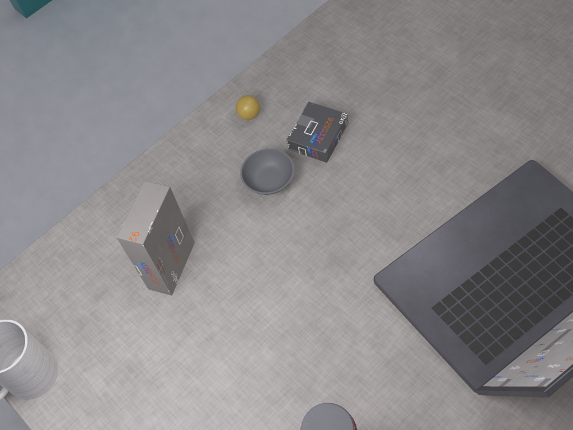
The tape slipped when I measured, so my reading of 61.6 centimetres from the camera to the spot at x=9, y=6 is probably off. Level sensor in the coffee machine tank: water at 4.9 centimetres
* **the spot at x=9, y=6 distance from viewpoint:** 257.1 centimetres
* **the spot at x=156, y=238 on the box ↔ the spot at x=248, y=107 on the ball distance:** 33.6 centimetres
